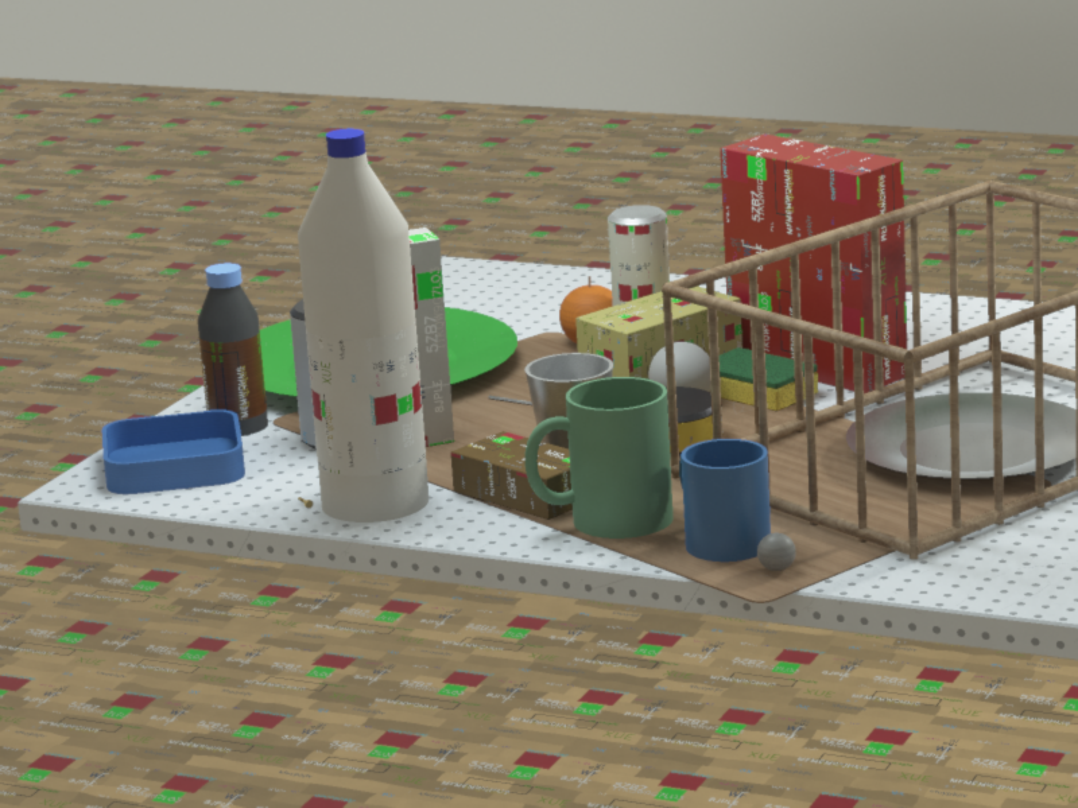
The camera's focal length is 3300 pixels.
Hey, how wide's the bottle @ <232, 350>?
0.05 m

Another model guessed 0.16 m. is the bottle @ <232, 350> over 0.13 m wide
Nope

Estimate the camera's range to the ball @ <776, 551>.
2.48 m

